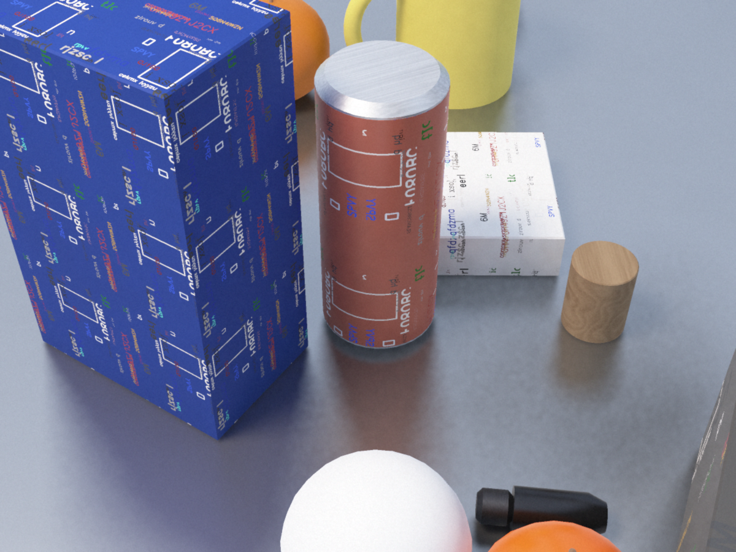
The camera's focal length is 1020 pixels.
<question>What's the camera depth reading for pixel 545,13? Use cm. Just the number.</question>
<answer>69.8</answer>
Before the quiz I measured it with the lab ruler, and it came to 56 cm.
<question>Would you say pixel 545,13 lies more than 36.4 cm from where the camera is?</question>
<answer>yes</answer>
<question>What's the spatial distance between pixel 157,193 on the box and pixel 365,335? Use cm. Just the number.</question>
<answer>11.5</answer>
